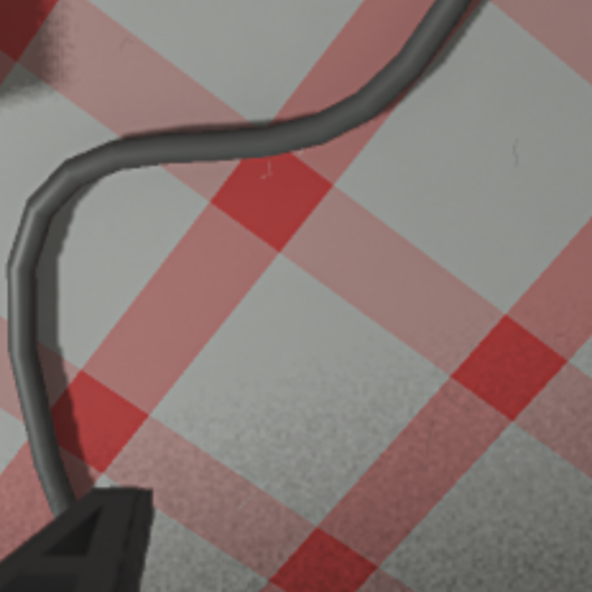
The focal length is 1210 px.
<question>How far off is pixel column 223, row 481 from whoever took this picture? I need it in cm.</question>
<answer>24.8</answer>
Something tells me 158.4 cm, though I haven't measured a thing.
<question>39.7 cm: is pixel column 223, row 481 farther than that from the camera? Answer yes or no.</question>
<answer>no</answer>
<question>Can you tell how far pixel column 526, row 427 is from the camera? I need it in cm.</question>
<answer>24.7</answer>
